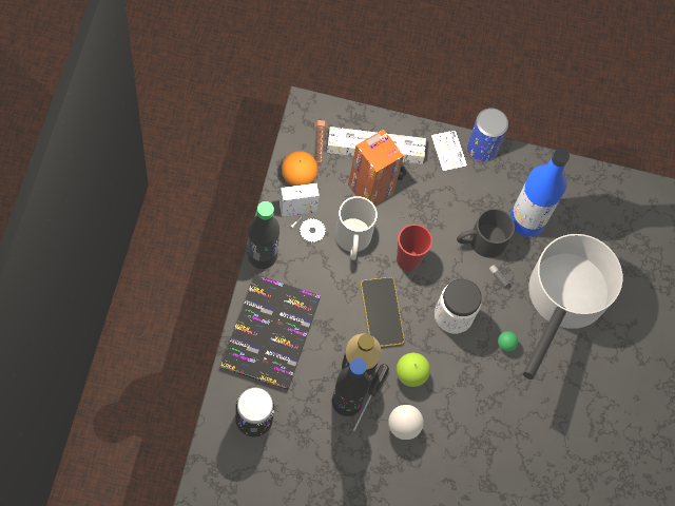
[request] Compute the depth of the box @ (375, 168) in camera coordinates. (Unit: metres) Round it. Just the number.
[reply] 2.5
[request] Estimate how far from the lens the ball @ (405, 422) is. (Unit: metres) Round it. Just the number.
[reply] 2.5
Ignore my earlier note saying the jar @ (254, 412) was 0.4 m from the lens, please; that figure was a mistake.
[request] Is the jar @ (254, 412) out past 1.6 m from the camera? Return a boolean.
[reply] True
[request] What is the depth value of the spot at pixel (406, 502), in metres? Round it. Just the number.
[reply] 2.5
